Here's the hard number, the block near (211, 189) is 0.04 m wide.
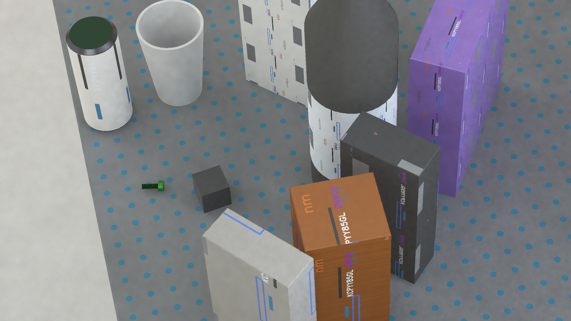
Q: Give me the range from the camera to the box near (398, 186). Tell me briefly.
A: That's 1.58 m.
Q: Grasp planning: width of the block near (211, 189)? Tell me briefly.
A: I'll go with the given 0.04 m.
